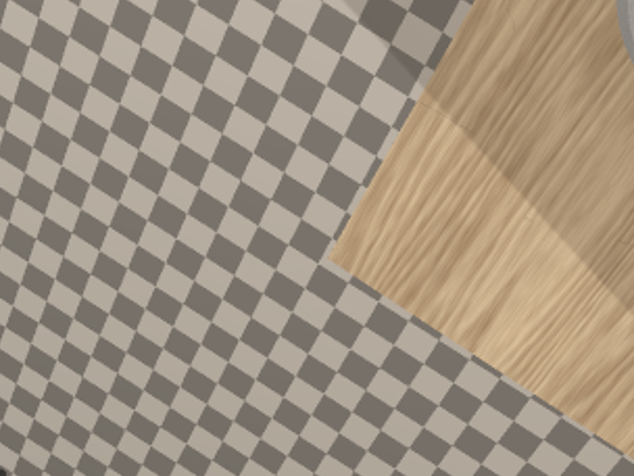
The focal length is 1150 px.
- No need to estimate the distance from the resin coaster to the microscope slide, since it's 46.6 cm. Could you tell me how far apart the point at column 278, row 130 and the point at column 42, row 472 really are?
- 24.5 cm
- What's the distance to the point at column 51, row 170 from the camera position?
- 49.2 cm
